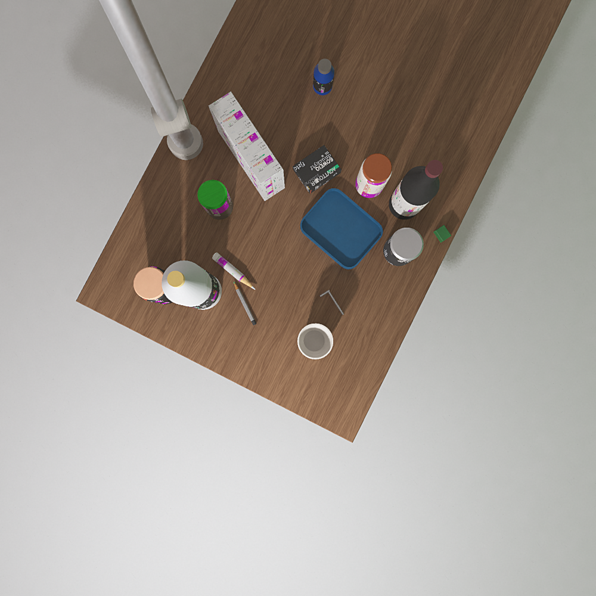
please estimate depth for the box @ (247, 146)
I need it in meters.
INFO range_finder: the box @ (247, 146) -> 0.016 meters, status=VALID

About 1.203 meters, going by the photo. Is 0.016 meters a typo?

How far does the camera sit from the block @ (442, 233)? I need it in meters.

1.329 meters

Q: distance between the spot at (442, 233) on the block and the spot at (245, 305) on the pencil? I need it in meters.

0.497 meters

